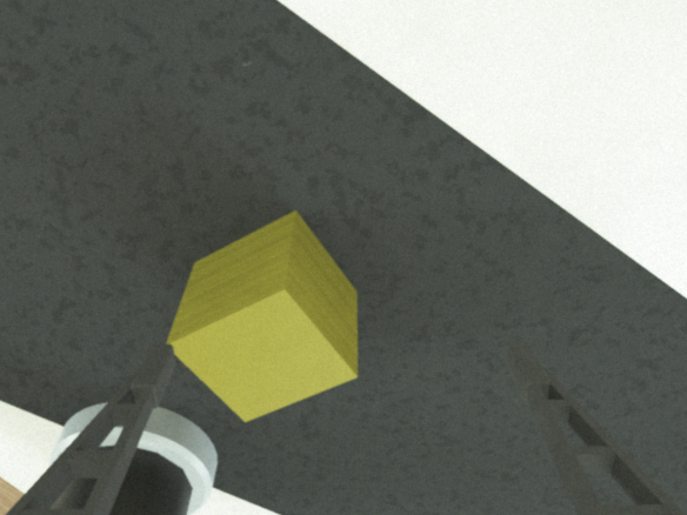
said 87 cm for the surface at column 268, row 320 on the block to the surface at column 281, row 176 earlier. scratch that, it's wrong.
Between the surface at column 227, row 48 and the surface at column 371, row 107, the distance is 6 cm.
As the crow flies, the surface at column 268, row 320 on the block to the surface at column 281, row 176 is 6 cm.
